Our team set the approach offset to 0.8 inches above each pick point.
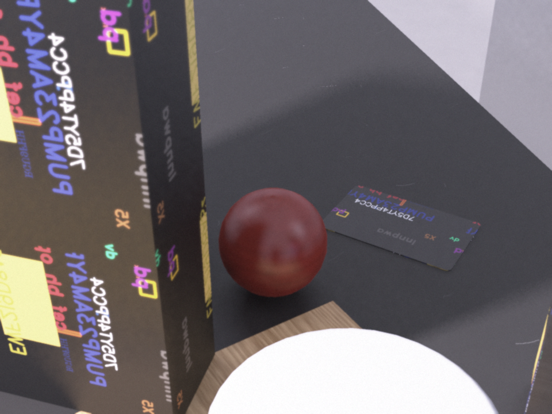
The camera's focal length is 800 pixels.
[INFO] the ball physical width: 2.2 inches
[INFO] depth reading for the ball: 15.8 inches
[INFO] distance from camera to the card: 19.2 inches
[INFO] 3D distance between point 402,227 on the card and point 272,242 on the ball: 4.7 inches
